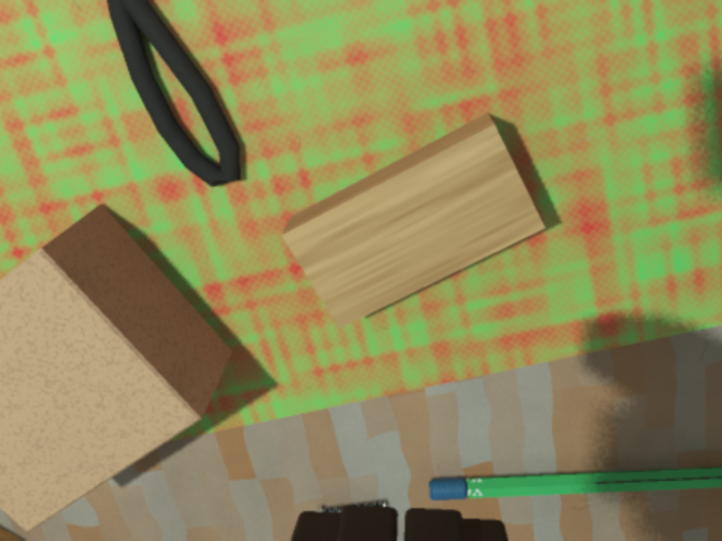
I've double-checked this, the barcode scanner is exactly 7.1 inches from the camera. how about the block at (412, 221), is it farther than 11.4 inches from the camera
nope
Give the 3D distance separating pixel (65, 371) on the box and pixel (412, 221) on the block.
about 3.9 inches
